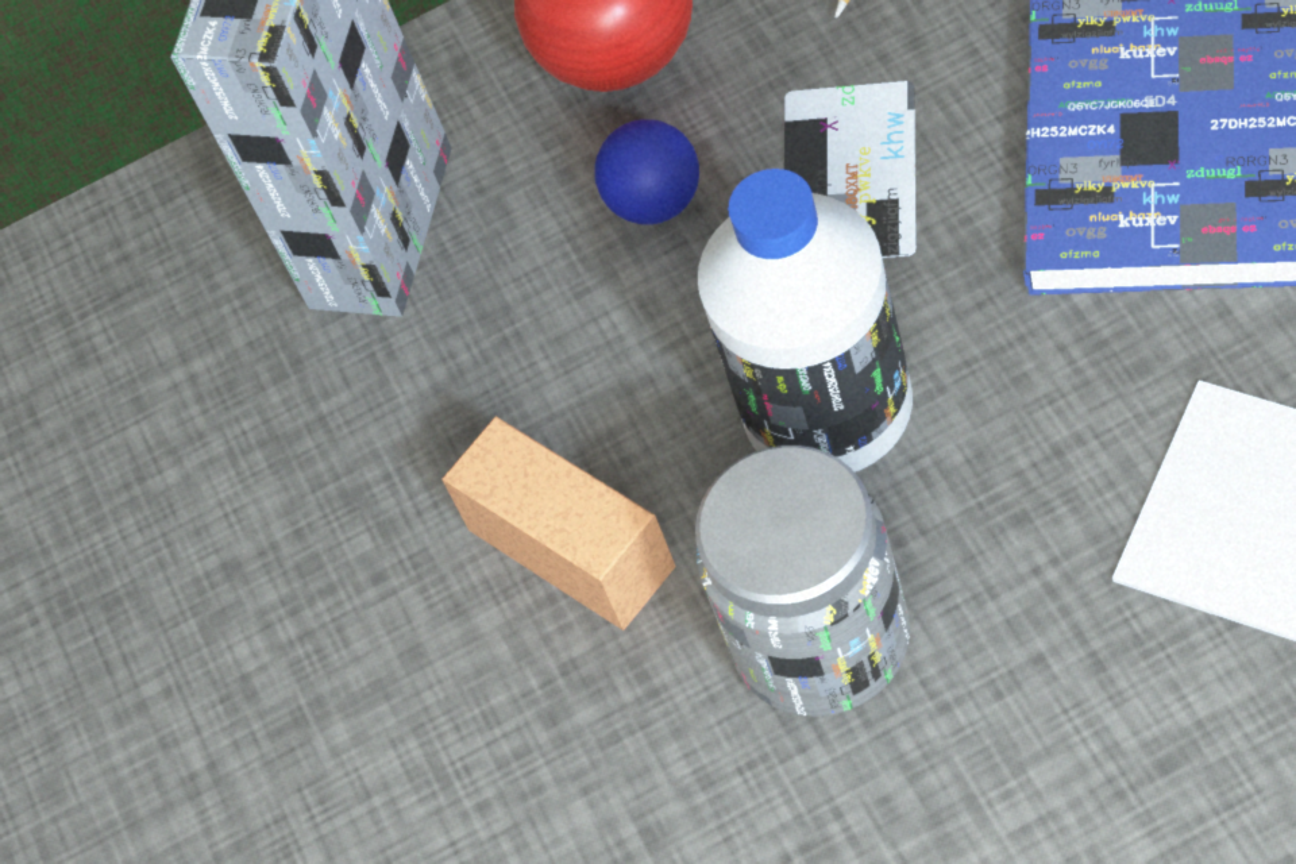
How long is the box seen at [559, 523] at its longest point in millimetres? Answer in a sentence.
It's about 89 millimeters long.
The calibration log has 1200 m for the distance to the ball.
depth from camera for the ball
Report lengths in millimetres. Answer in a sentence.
1200 m can't be right. It looks like about 1182 millimeters.
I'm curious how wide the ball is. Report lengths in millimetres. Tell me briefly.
Something like 42 millimeters.
